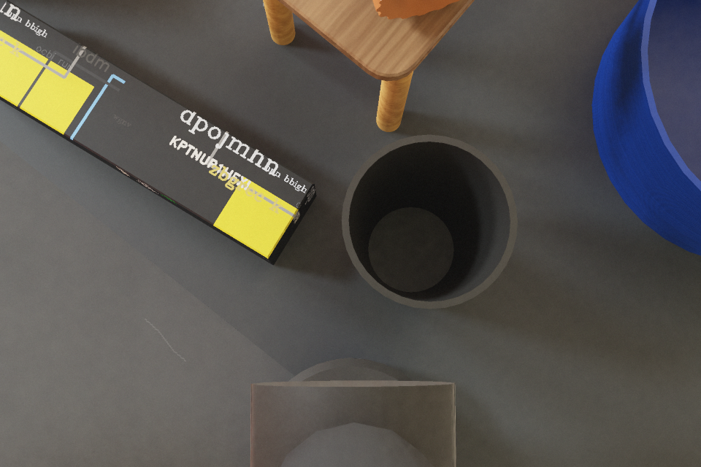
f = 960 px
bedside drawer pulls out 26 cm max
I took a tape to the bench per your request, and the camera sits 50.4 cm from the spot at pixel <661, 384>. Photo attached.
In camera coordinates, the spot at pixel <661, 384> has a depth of 50.4 cm.
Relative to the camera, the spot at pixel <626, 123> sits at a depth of 46.1 cm.
